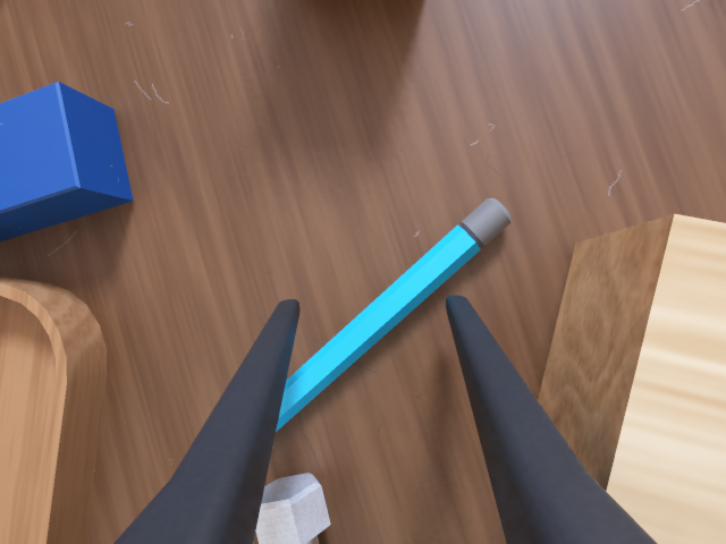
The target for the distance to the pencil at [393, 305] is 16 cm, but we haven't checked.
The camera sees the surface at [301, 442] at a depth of 11.3 cm.
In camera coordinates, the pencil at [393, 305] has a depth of 10.2 cm.
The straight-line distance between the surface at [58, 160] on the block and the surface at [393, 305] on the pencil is 8.2 cm.
